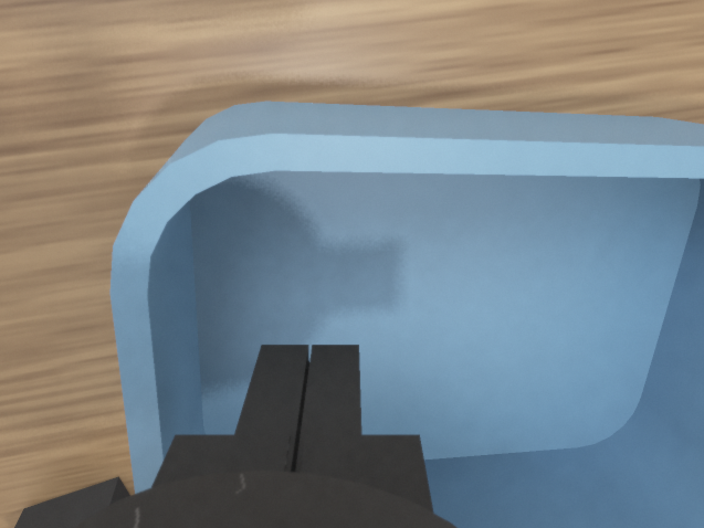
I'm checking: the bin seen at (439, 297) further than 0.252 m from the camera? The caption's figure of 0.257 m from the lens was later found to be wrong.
no

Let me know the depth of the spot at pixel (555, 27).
0.177 m

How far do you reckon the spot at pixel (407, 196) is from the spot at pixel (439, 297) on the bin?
0.043 m

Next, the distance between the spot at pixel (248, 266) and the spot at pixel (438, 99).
0.087 m

